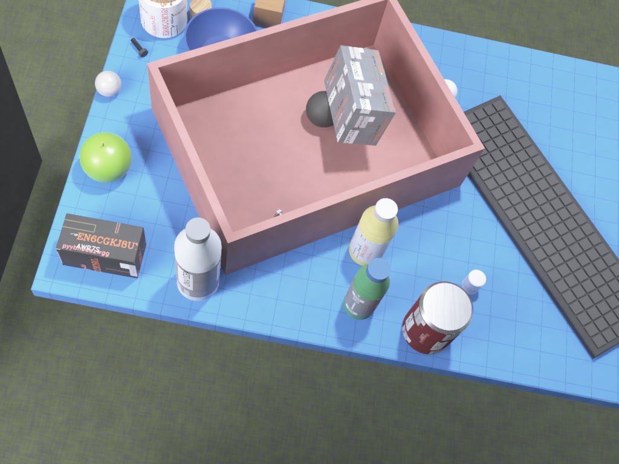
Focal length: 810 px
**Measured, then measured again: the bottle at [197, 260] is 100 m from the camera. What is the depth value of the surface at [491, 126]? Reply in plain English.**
131.4 cm.

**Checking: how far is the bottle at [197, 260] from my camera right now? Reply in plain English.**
Roughly 102.5 cm. The 100 m figure must have the wrong number or unit.

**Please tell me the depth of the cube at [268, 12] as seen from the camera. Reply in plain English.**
About 132.3 cm.

